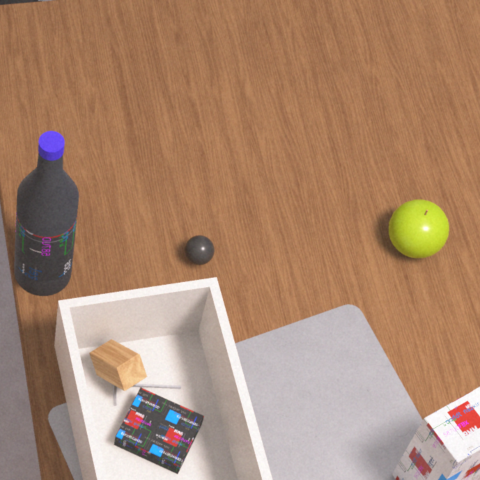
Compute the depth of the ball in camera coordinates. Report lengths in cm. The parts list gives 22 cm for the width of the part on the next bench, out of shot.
210 cm
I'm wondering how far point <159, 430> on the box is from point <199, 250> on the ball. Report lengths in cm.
26 cm
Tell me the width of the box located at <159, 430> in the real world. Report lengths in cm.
9 cm
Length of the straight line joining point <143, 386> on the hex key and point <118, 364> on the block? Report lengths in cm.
7 cm
